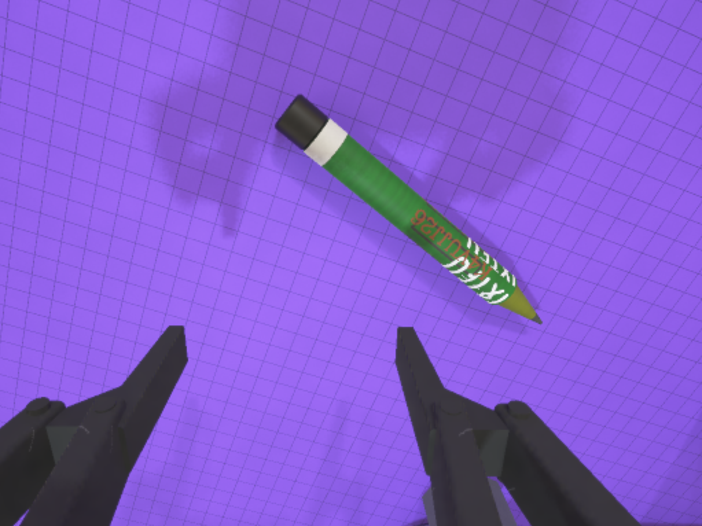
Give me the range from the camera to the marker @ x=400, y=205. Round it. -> Roughly 16 cm.
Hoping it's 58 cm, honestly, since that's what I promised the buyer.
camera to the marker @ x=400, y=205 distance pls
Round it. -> Somewhere near 16 cm.
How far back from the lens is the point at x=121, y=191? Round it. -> 17 cm, roughly.
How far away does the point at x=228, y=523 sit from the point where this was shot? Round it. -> Roughly 25 cm.
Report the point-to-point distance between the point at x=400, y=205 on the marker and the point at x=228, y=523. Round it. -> Around 21 cm.
